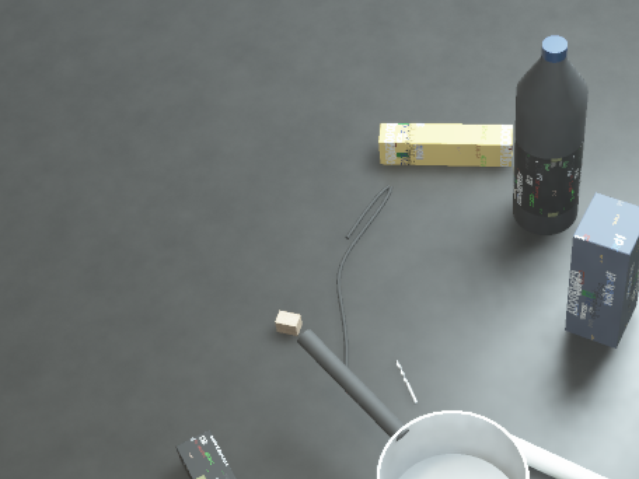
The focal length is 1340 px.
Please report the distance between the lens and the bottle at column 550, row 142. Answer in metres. 1.67 metres
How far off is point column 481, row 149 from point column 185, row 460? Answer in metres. 0.61 metres
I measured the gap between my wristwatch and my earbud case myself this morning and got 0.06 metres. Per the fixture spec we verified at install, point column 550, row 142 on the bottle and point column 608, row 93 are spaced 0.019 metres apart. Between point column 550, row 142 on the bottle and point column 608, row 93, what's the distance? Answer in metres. 0.019 metres can't be right. It looks like about 0.34 metres.
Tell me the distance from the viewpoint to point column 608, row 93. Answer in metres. 1.97 metres
